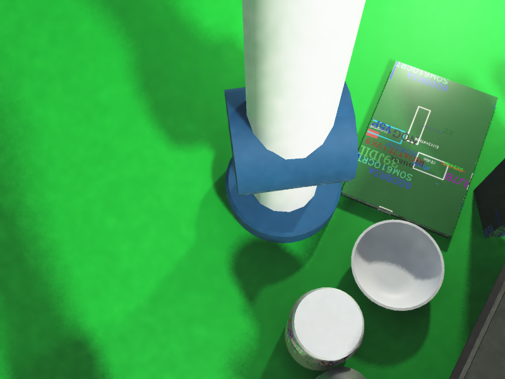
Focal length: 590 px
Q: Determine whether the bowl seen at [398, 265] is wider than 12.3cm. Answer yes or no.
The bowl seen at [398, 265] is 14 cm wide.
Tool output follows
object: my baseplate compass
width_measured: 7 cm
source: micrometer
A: yes
